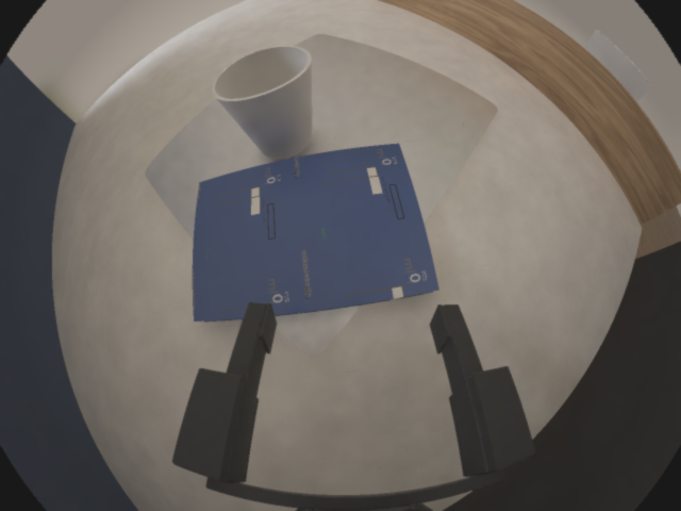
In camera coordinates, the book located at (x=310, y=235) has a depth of 20 centimetres.
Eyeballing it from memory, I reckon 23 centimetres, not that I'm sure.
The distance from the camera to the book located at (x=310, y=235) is 20 centimetres.
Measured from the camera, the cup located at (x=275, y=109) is 16.5 centimetres away.
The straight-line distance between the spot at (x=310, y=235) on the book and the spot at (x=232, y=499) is 30.8 centimetres.
